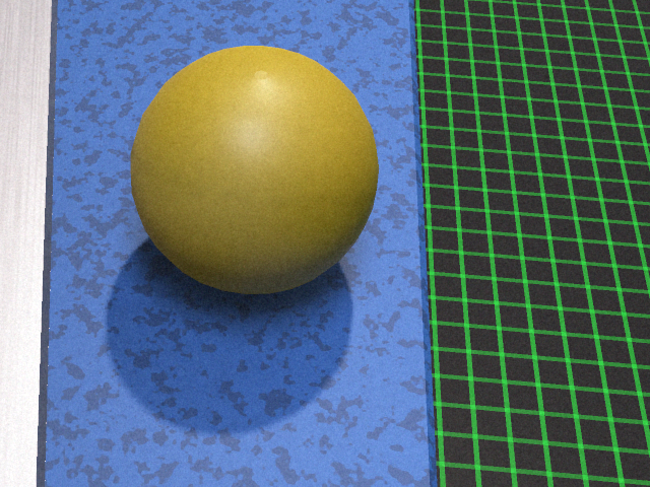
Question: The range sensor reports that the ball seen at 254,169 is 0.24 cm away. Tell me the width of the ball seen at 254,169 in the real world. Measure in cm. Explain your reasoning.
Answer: 0.24 cm can't be right, so I'll go by the picture.
Depth: about 24.1 cm
Edges: (131, 169), (378, 169)
Size in the image = 378 - 131 = 247 px
Focal length: about 1100 px
Real size = depth * size in the image / focal length = 24.1 * 247 / 1100 = 5.4 cm
